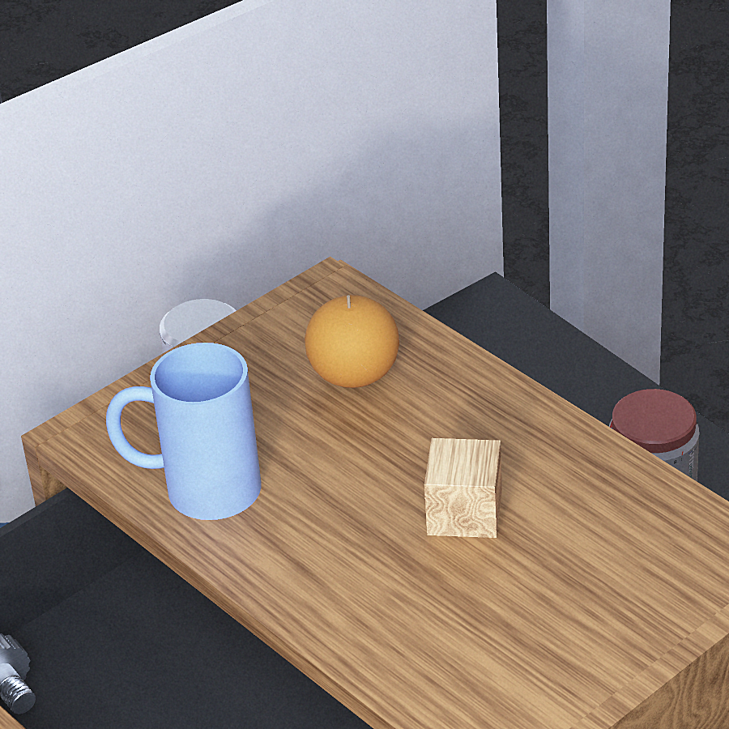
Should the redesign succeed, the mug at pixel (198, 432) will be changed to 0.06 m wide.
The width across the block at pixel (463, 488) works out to 0.05 m.
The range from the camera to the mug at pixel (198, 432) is 1.54 m.
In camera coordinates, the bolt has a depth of 1.63 m.
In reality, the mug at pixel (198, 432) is 0.1 m wide.
